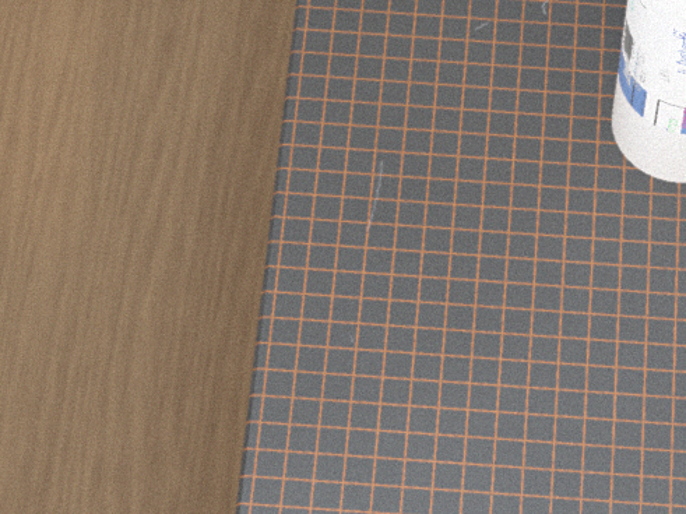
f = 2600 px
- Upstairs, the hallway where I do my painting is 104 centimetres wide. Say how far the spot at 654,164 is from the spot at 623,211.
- about 2.4 centimetres
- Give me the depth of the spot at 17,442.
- about 208.2 centimetres
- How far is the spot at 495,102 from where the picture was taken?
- about 113.6 centimetres
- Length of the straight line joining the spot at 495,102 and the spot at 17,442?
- about 102.2 centimetres
